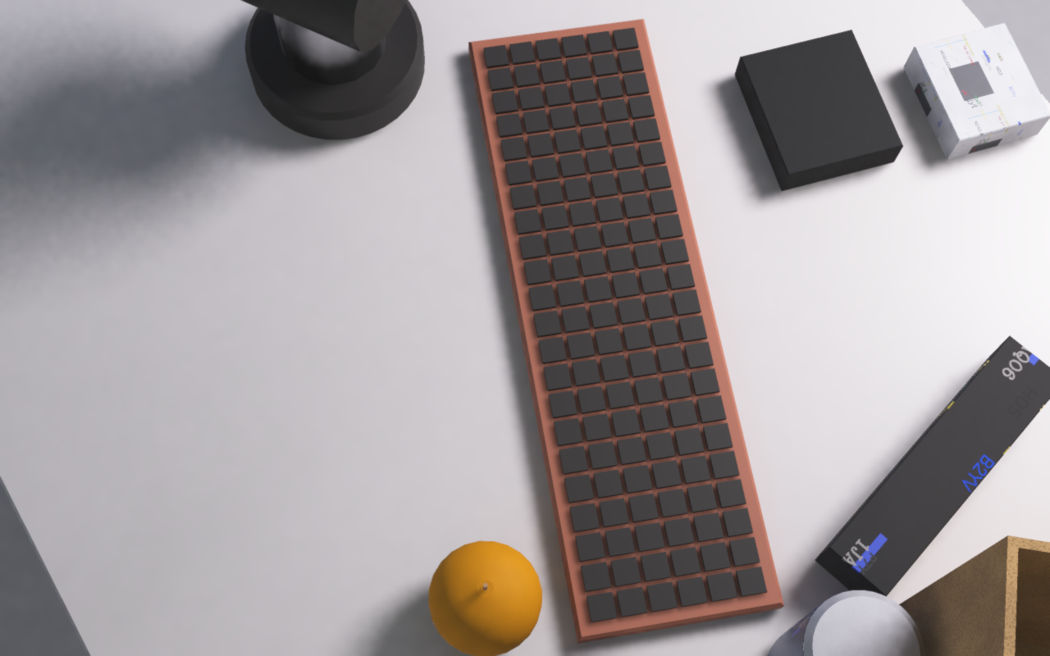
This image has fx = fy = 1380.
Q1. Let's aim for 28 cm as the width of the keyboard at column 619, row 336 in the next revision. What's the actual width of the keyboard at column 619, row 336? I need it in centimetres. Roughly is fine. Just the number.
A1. 13

